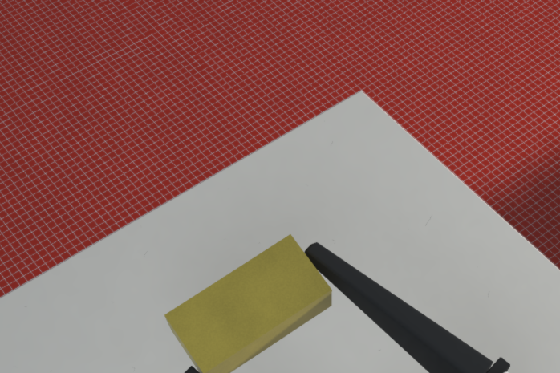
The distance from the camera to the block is 47 cm.
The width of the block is 4 cm.
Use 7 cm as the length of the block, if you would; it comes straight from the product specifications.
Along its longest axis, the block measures 7 cm.
